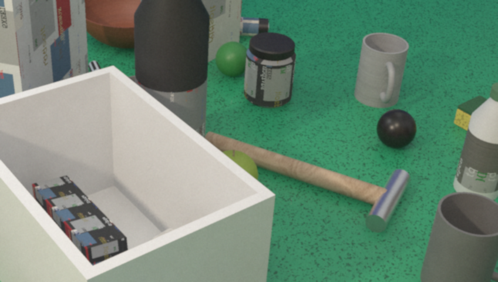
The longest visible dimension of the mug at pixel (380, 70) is 118 mm.
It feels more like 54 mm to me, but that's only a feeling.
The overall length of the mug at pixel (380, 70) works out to 118 mm.
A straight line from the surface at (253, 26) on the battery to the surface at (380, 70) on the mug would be 289 mm long.
